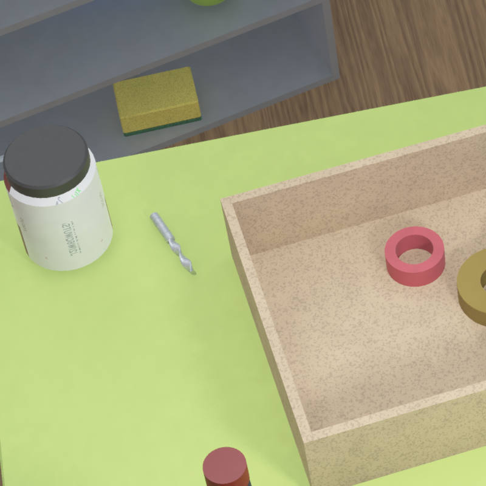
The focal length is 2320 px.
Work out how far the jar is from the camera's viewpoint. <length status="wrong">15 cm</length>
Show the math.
Physical size: about 12.7 cm
Opposite edges: (36, 127), (79, 267)
Size in pixels = sqrt((79 - 36)^2 + (267 - 127)^2) = 146 px
Depth = focal length * physical size / size in pixels = 2320 * 12.7 / 146 = 201.8 cm
